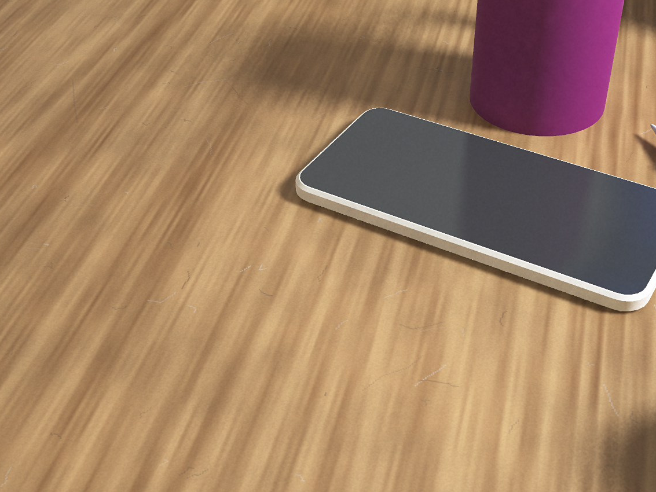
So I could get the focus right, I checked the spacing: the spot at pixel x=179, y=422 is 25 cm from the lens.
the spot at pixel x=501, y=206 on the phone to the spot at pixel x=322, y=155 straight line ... 6 cm
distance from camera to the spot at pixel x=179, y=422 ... 25 cm
